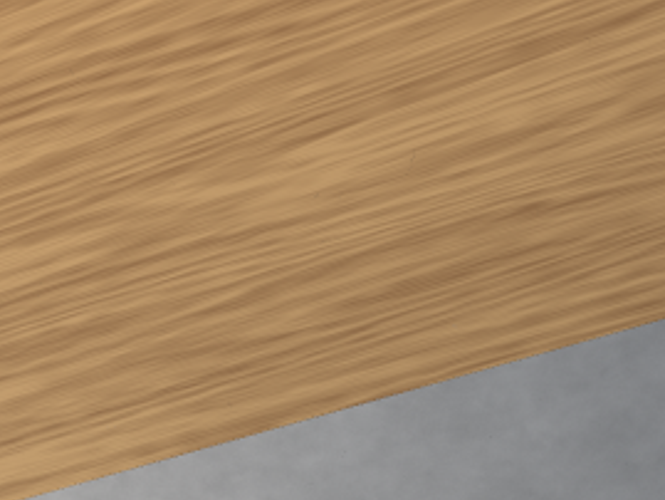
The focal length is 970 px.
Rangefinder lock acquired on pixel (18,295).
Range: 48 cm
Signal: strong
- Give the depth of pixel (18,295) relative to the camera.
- 48 cm
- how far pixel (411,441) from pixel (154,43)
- approx. 95 cm
